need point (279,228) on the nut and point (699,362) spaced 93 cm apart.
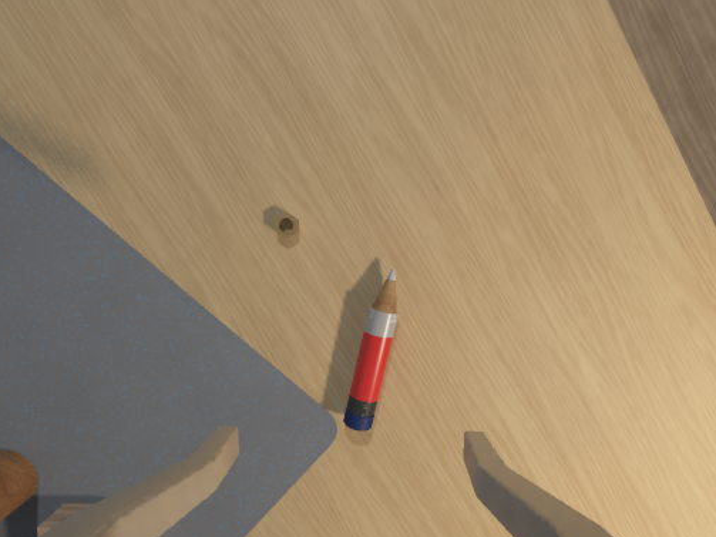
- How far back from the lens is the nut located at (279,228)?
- I'd say 25.9 cm.
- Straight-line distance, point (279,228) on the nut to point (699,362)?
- About 27.6 cm.
